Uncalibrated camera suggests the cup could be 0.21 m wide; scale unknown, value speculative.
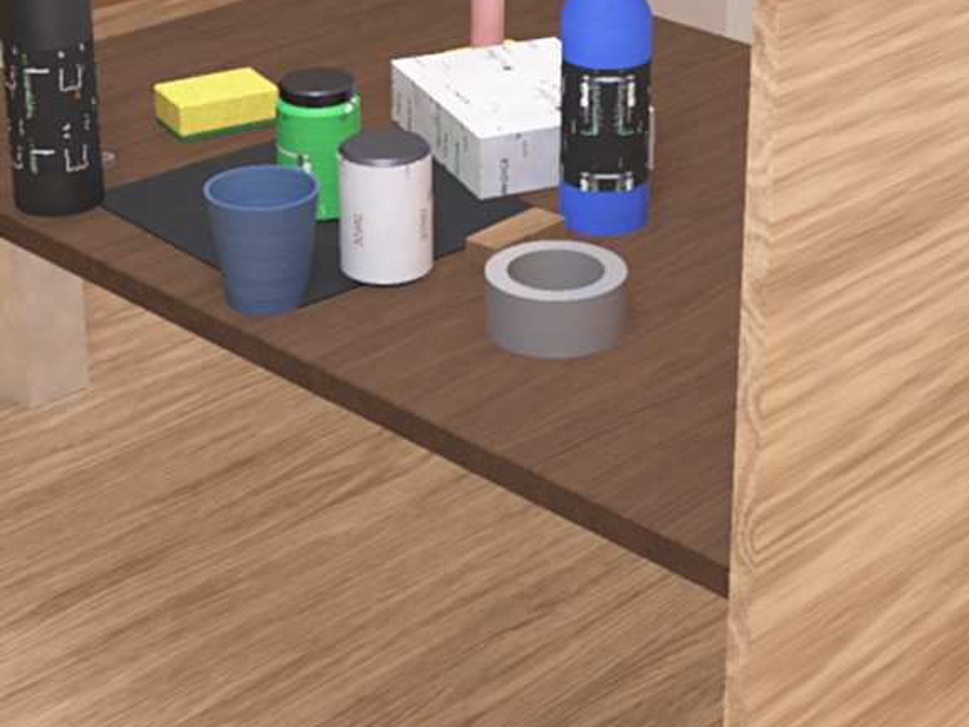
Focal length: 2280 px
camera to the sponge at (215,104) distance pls approximately 2.1 m
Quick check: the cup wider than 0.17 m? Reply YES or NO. NO
